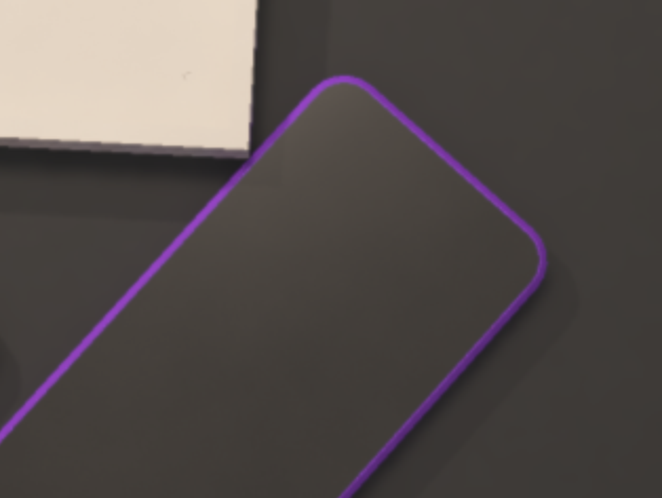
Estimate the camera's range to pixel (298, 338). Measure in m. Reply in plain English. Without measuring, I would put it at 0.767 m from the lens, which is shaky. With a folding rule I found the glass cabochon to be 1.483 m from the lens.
0.506 m.
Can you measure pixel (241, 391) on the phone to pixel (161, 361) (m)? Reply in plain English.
~0.022 m
